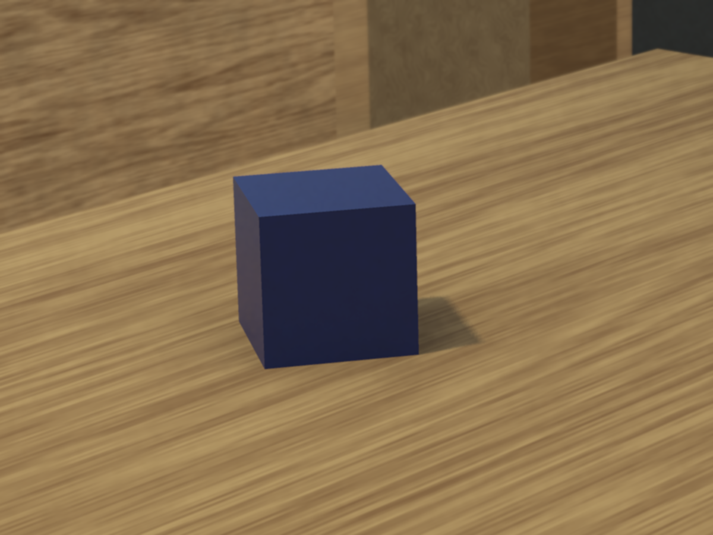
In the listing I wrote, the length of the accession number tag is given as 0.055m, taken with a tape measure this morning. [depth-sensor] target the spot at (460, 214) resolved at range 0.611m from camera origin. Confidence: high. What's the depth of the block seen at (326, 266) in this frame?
roughly 0.507m
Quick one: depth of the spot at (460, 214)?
0.611m
